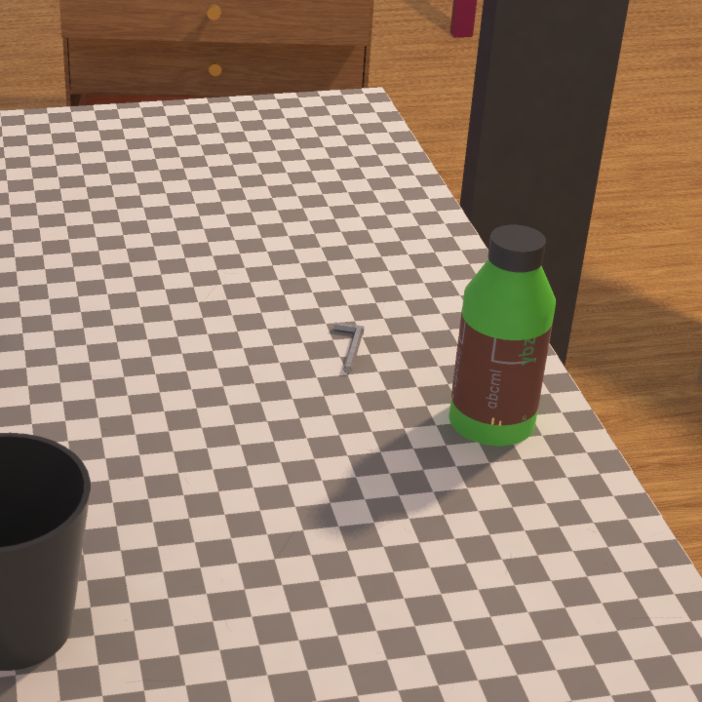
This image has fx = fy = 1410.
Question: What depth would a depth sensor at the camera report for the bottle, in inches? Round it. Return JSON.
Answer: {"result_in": 31}

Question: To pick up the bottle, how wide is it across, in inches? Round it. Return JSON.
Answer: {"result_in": 2}

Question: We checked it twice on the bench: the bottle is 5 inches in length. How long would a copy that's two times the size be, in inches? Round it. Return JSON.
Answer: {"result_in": 10}

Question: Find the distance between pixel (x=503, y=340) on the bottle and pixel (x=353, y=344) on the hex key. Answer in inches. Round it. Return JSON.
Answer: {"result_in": 5}

